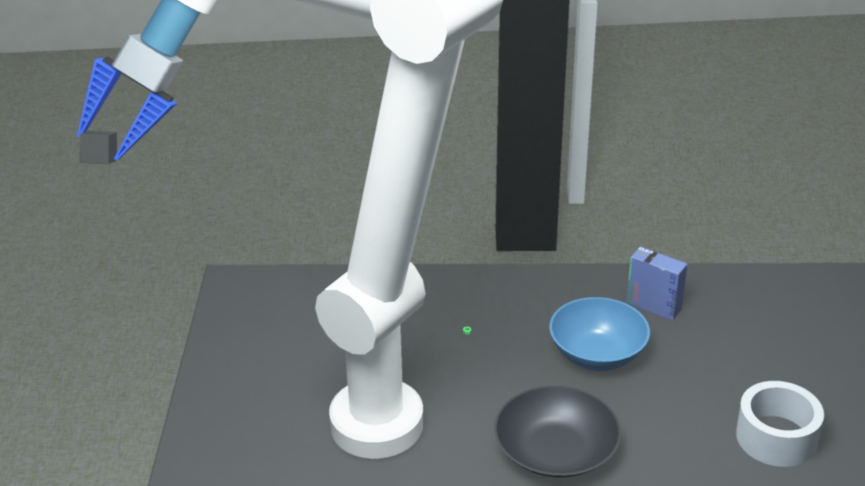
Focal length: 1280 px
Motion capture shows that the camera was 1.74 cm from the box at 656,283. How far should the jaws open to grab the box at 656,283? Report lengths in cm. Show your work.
1.74 cm can't be right, so I'll go by the picture.
Depth ≈ 173.8 cm
Endpoints: (629, 274), (683, 293)
Size in pixels = √((683 − 629)² + (293 − 274)²) = 57 px
Actual size = depth × size in pixels ÷ focal length = 173.8 × 57 ÷ 1280 = 7.7 cm
